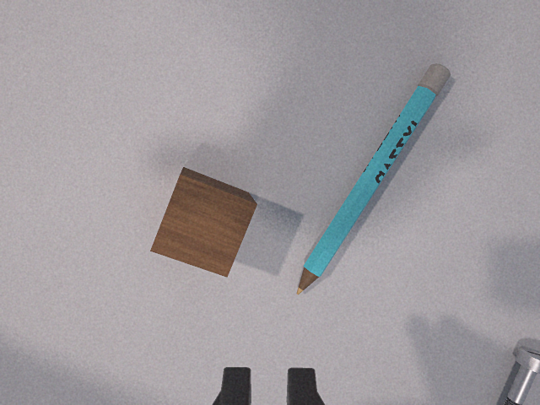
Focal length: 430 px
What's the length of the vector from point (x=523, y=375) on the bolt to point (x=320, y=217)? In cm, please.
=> 13.8
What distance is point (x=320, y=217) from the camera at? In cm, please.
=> 19.8
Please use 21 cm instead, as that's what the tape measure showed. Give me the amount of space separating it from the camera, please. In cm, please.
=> 21
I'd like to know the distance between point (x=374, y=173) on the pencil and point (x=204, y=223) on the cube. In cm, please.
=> 8.4
